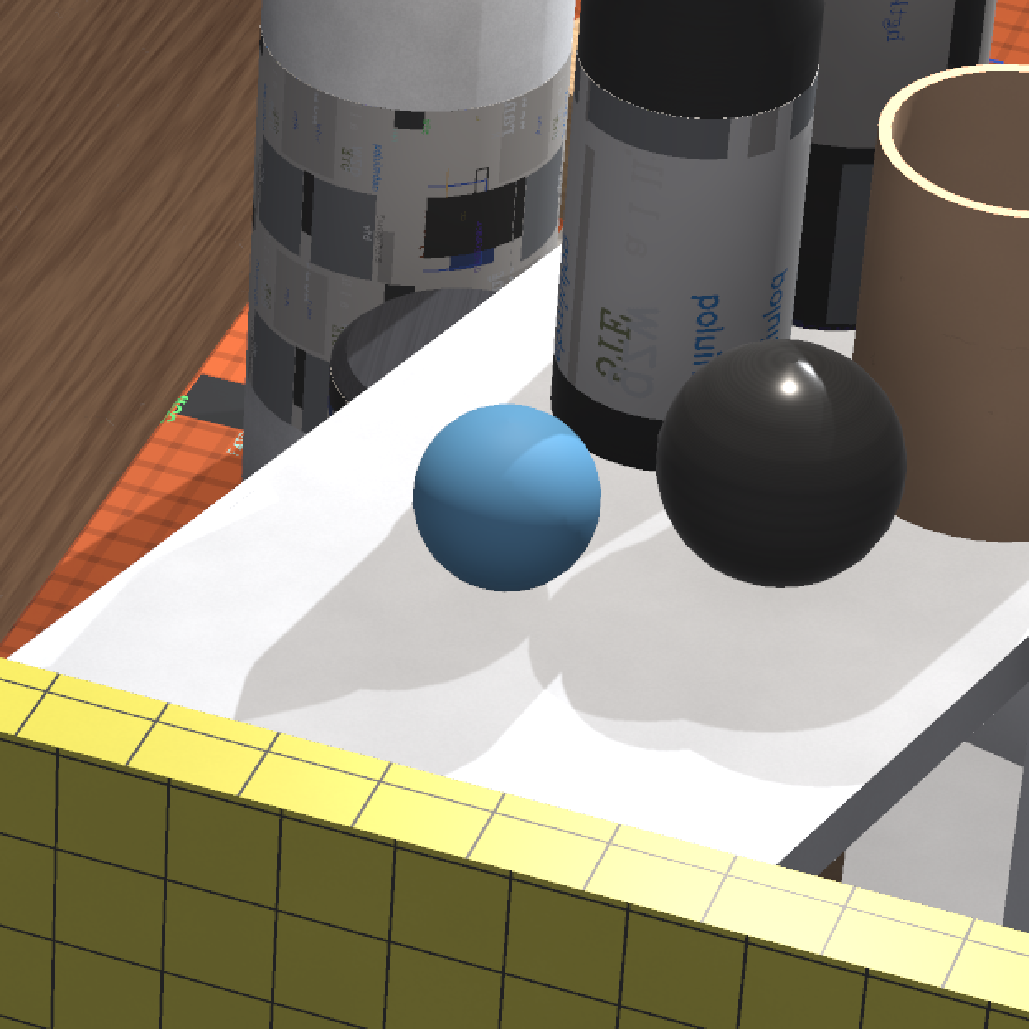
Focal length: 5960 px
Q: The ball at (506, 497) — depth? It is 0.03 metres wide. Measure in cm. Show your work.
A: Physical span ≈ 3.0 cm (from the question)
Edge pixels: (413, 497), (600, 497)
Span in pixels = 600 − 413 = 187 px
Depth = focal length × physical span ÷ span in pixels = 5960 × 3.0 ÷ 187 = 95.6 cm
